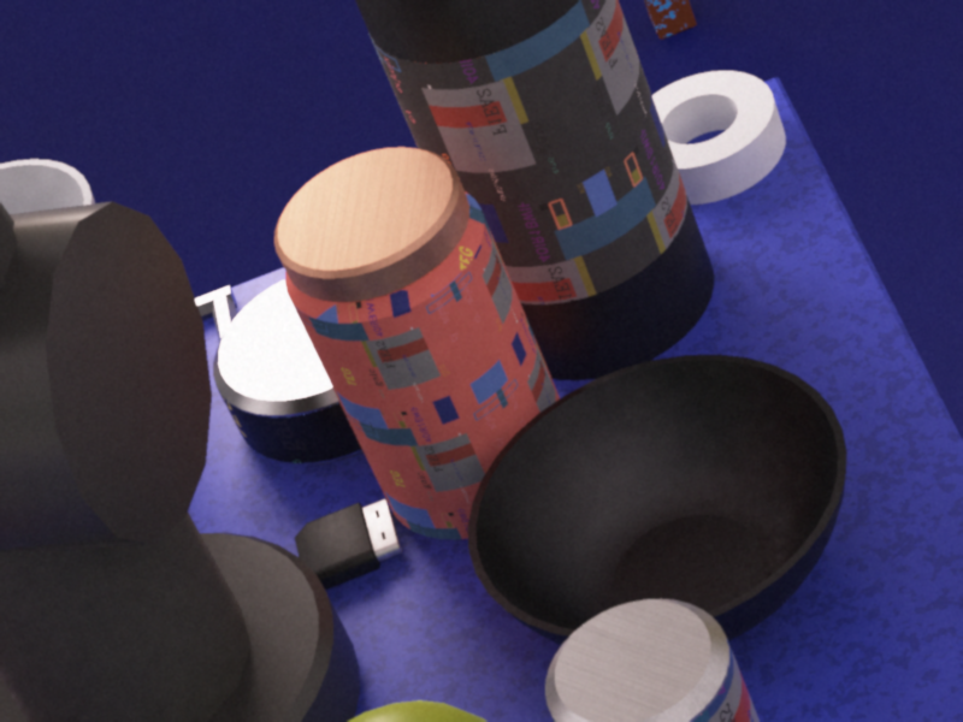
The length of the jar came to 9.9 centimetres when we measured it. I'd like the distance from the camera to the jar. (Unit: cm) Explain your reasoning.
Actual size ≈ 9.9 cm (given)
Opposite edges: (340, 161), (488, 467)
Size in pixels = √((488 - 340)² + (467 - 161)²) = 340 px
Focal length ≈ 2890 px
Distance from the camera = focal length · actual size / size in pixels = 2890 · 9.9 / 340 = 84.2 cm
